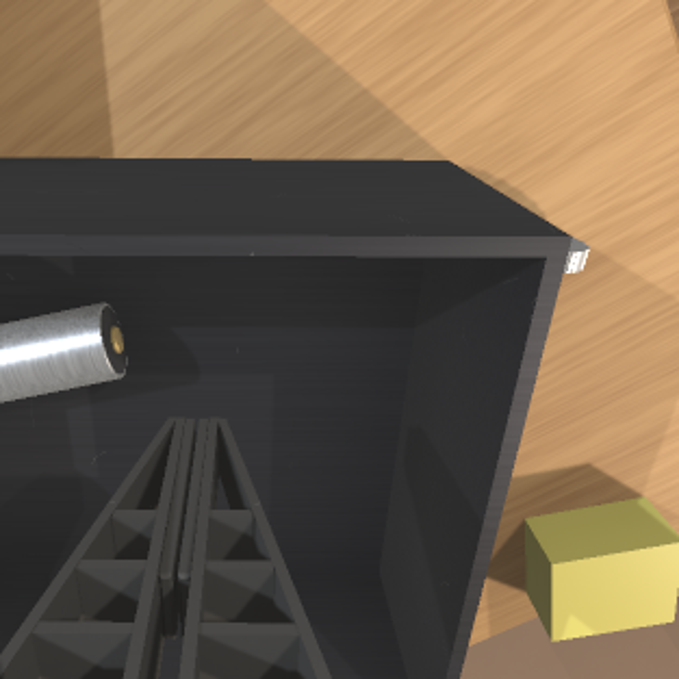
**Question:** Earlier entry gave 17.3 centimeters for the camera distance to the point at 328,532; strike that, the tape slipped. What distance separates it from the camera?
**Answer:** 21.8 centimeters

